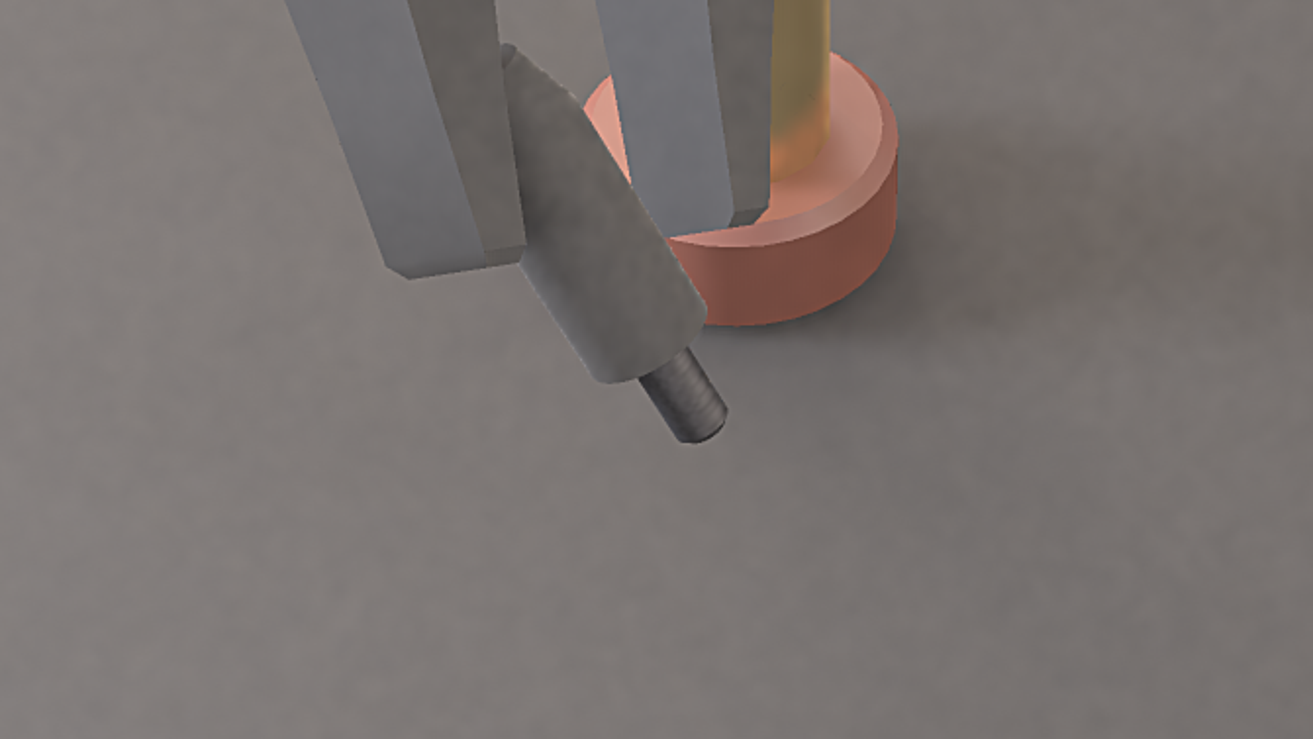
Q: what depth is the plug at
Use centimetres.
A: around 27.8 cm
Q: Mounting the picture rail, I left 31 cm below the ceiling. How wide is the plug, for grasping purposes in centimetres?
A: around 1.2 cm
